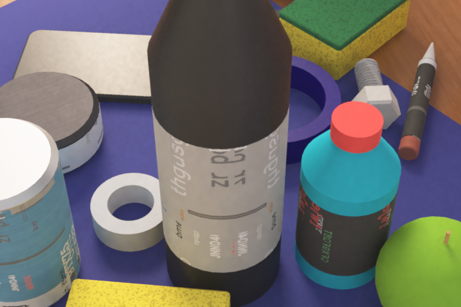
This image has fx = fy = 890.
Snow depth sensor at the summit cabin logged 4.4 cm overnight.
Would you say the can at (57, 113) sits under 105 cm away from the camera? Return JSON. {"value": true}
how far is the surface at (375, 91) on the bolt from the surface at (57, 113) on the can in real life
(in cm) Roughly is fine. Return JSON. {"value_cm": 24}
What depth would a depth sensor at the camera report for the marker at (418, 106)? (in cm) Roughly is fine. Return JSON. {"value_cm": 69}
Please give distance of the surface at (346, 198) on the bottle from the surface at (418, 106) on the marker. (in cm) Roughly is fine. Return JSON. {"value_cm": 19}
